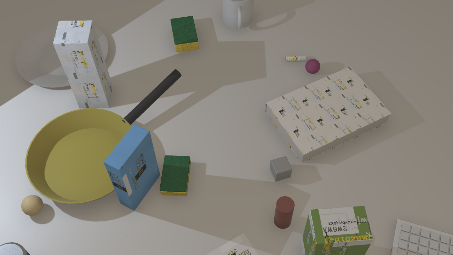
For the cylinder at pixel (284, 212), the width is 34 millimeters.
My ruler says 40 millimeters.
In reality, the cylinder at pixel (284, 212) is 40 millimeters wide.
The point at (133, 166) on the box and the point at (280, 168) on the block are 360 millimeters apart.
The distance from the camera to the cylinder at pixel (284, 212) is 1134 millimeters.
